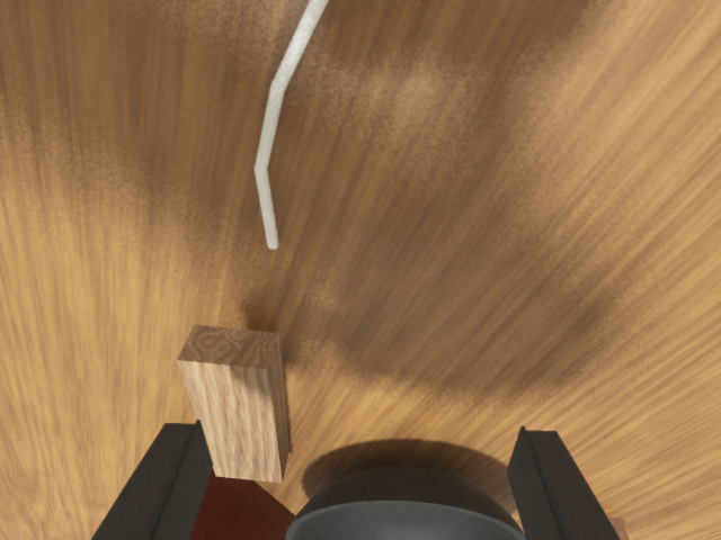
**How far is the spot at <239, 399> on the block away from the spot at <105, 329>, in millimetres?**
53 millimetres

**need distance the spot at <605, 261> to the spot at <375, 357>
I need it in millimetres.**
76 millimetres

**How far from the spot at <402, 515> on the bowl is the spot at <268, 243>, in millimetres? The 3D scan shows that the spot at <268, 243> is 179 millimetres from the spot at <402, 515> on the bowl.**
179 millimetres

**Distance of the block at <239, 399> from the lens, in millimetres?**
147 millimetres

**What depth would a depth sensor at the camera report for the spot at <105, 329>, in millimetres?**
151 millimetres

